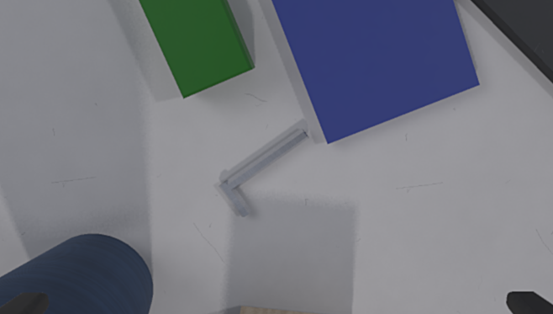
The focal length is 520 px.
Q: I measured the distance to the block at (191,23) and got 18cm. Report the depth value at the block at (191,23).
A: 18cm
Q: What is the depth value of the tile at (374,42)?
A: 19.2cm
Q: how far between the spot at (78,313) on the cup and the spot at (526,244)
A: 17.3cm
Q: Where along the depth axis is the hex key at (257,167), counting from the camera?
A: 20.4cm
